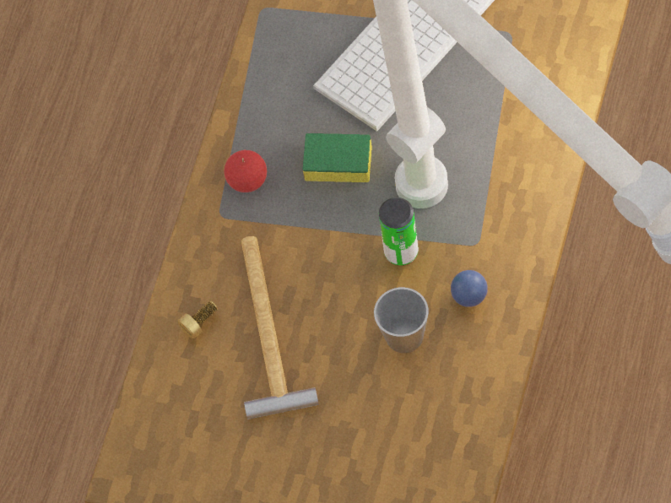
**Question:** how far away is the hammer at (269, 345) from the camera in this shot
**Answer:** 16.1 feet

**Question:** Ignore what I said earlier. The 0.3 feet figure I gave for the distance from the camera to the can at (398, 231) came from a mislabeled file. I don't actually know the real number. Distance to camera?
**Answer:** 16 feet

